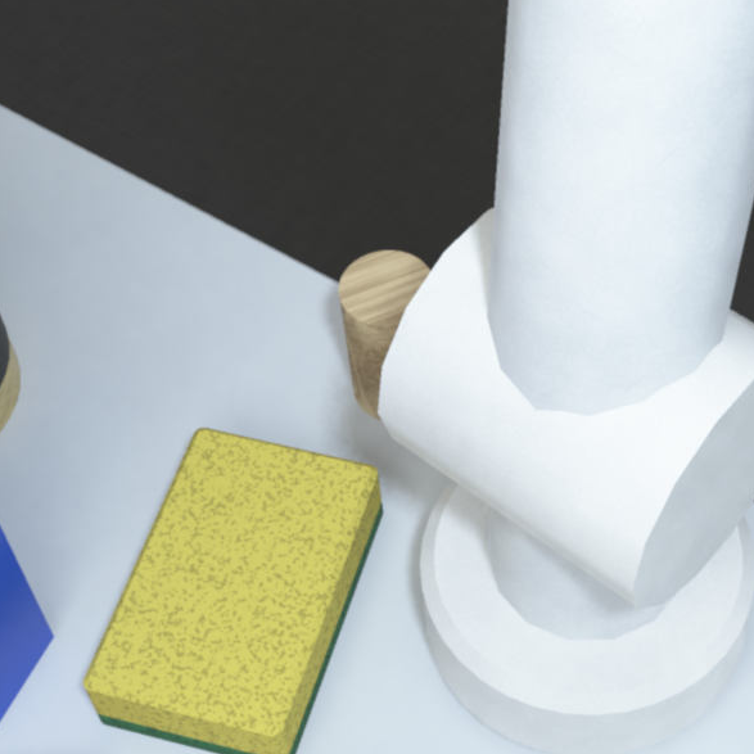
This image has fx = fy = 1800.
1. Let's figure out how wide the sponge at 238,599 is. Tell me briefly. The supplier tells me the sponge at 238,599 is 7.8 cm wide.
7.8 cm wide.
